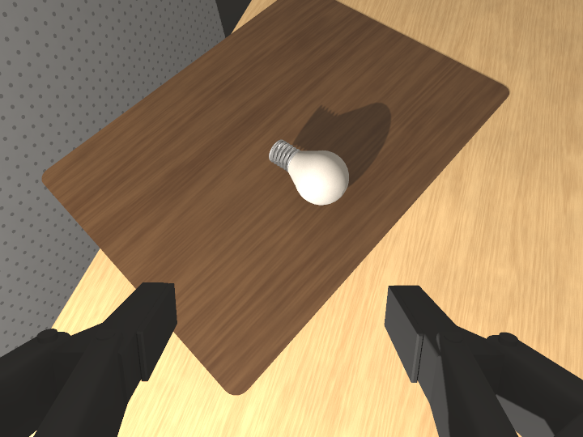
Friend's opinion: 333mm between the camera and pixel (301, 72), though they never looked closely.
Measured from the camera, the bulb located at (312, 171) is 333mm away.
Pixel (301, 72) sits 459mm from the camera.
